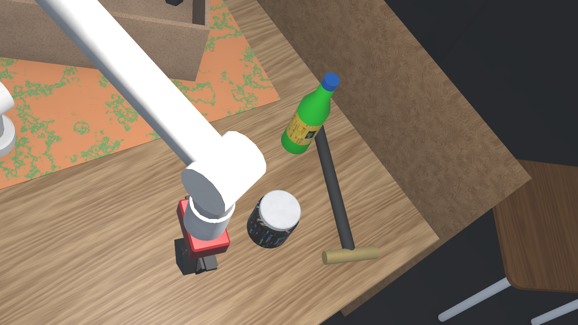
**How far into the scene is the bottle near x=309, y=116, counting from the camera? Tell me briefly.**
Around 1247 mm.

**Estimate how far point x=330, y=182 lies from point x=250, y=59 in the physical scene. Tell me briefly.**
About 335 mm apart.

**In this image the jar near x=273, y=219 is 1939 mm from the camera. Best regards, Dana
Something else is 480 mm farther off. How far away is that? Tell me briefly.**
Going by the figure you gave, it's 2419 mm.

